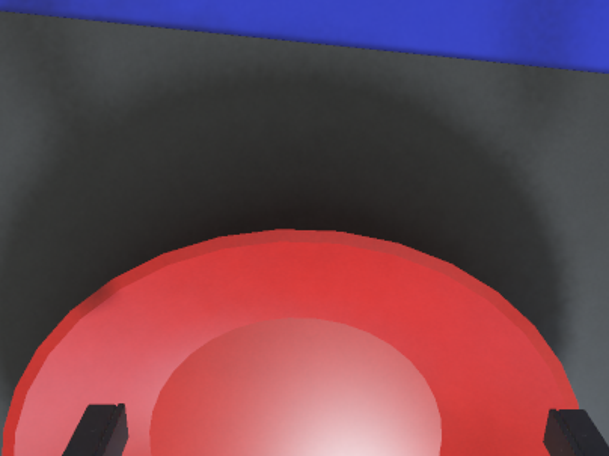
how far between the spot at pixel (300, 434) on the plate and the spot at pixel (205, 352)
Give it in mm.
39 millimeters
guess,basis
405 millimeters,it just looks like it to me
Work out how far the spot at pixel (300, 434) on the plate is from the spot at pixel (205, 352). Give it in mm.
39 millimeters
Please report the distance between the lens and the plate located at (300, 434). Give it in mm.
192 millimeters
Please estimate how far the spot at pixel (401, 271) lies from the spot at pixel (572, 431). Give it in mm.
50 millimeters
